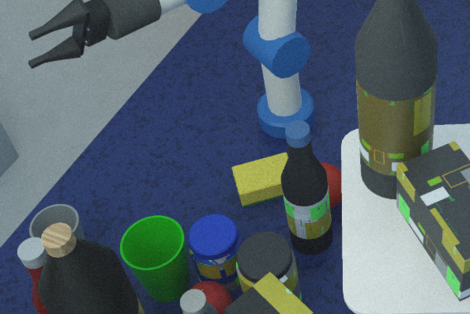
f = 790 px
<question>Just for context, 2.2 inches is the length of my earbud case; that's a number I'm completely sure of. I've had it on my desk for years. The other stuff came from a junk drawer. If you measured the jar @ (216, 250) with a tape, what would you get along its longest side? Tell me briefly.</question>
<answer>The longest visible dimension of the jar @ (216, 250) is 3.4 inches.</answer>
